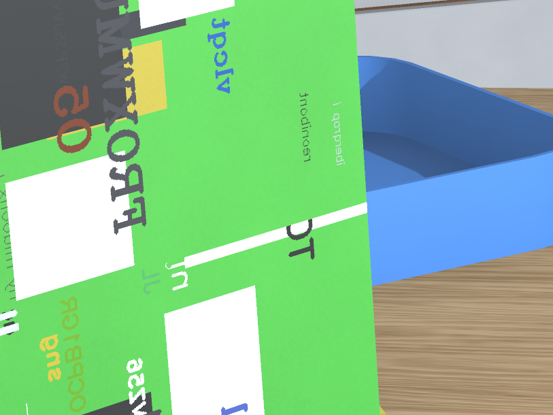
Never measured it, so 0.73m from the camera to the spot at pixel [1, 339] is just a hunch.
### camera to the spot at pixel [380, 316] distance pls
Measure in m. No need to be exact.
1.15m

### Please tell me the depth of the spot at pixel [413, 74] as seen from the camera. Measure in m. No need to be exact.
1.35m

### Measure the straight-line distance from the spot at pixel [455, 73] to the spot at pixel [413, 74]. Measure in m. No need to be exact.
1.1m

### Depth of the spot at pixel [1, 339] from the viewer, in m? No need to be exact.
0.61m

